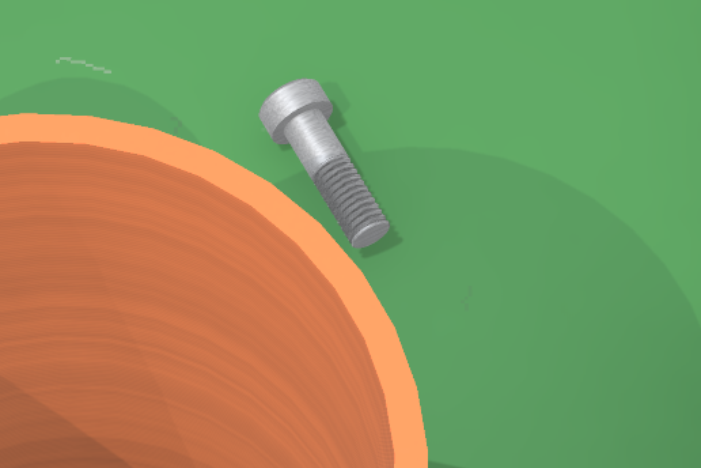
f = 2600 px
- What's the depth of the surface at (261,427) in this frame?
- 11.4 in
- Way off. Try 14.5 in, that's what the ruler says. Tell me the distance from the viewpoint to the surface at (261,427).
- 14.5 in
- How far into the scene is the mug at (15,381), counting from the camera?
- 14.8 in
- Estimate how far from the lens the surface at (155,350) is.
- 14.3 in
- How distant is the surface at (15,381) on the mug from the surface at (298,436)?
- 1.8 in
